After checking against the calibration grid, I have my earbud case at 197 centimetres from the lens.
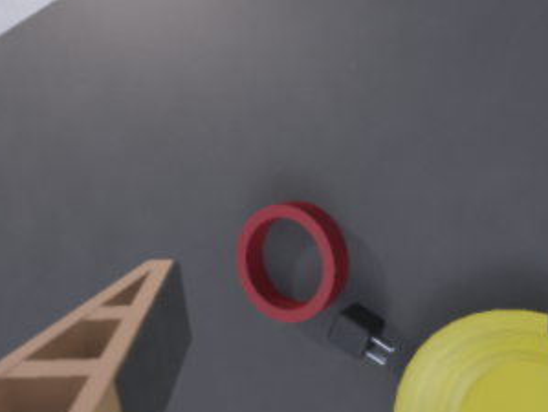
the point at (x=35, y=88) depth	69 centimetres.
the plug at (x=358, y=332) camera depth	45 centimetres.
